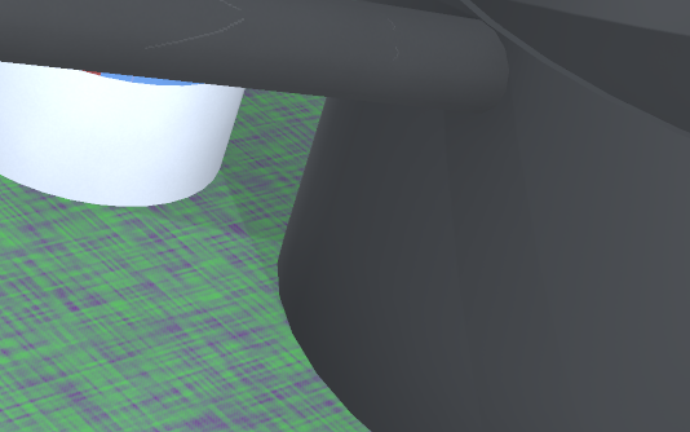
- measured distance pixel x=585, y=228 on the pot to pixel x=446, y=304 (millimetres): 45
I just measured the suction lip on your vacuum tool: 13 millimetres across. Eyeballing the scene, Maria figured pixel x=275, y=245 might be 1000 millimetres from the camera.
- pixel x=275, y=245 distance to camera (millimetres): 586
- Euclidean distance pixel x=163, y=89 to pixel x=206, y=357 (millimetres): 79
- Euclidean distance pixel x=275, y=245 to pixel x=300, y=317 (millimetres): 45
